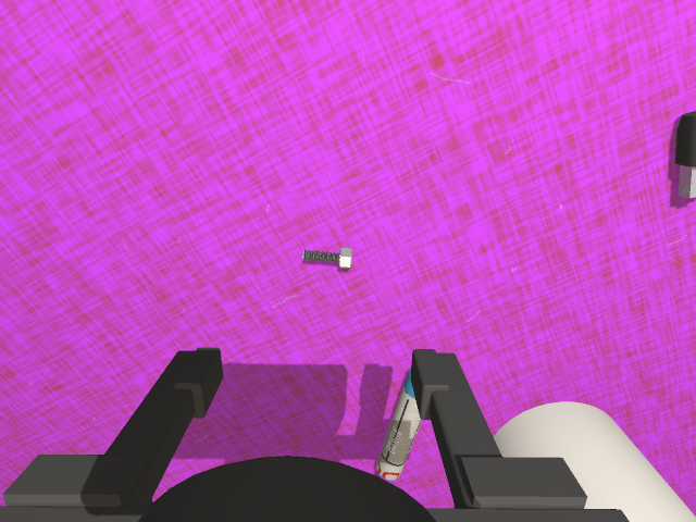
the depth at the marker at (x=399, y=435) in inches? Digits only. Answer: 8.7
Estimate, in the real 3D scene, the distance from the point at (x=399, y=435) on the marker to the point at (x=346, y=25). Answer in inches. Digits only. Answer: 8.2
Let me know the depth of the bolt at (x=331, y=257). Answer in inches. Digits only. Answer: 7.4
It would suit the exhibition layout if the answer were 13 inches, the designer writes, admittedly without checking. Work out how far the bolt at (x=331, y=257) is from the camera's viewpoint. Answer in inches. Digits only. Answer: 7.4
